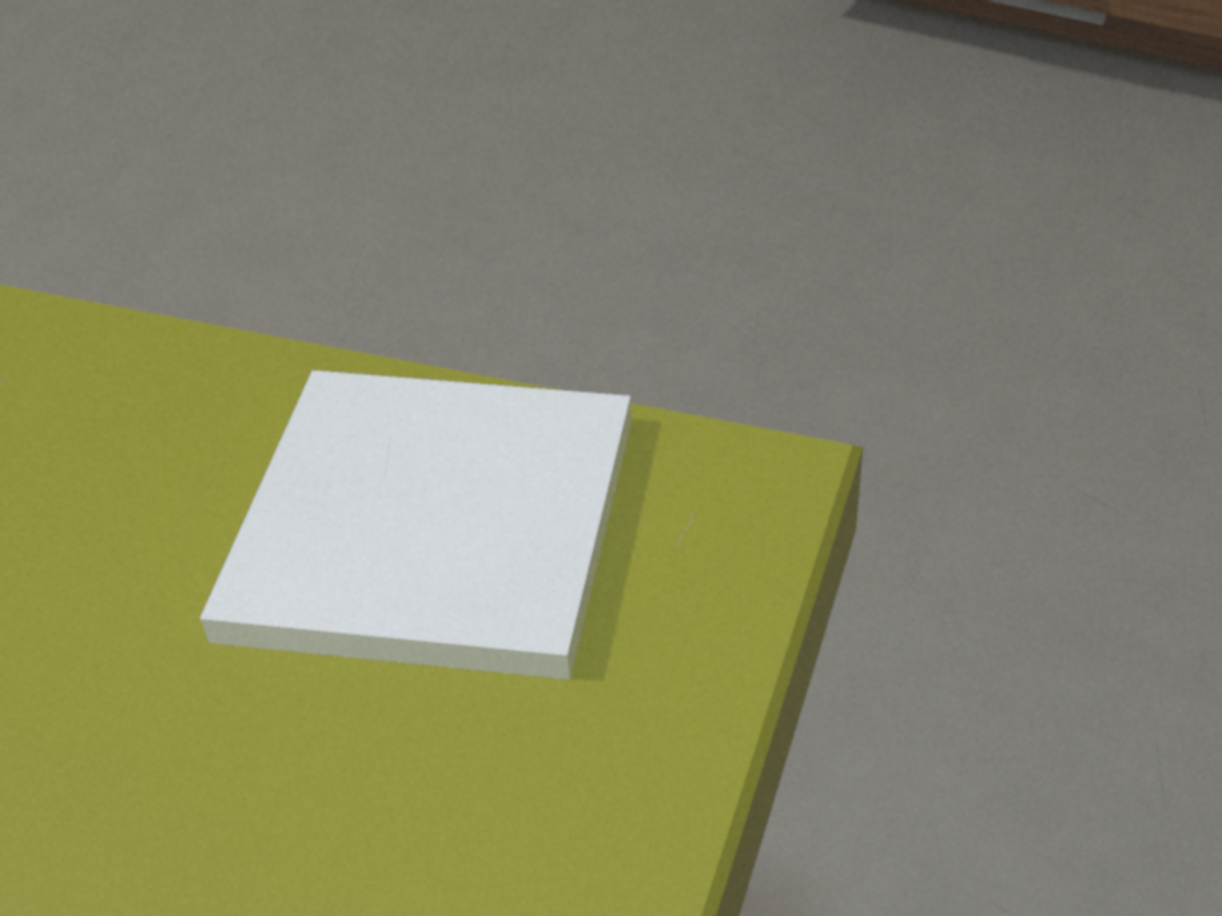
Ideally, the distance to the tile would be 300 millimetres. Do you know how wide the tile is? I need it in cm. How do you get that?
Distance: about 30.7 cm
Opposite edges: (252, 502), (602, 538)
Apparent size = sqrt((602 - 252)^2 + (538 - 502)^2) = 352 px
Focal length: about 1570 px
Real size = distance * apparent size / focal length = 30.7 * 352 / 1570 = 6.9 cm
